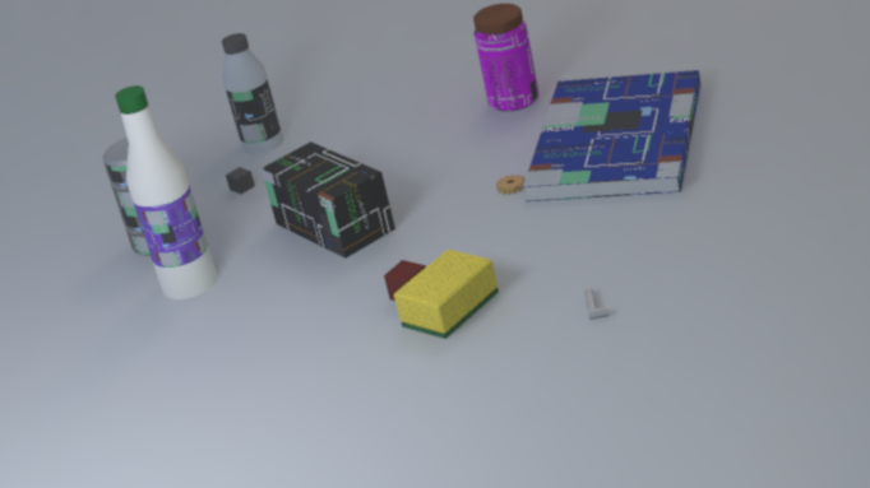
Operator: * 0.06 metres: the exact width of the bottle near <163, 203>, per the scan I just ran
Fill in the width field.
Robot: 0.06 metres
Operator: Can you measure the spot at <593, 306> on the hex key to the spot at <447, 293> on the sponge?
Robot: ~0.15 metres
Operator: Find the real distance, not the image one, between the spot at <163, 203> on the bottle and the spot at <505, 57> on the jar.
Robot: ~0.48 metres
